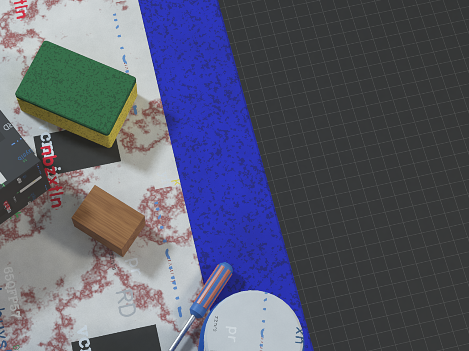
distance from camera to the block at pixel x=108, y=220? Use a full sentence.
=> The block at pixel x=108, y=220 is at a depth of 0.876 m.
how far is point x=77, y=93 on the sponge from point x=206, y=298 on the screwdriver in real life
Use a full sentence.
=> A straight line from point x=206, y=298 on the screwdriver to point x=77, y=93 on the sponge would be 0.214 m long.
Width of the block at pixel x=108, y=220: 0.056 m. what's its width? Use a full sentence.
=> Edge to edge, the block at pixel x=108, y=220 spans 0.056 m.
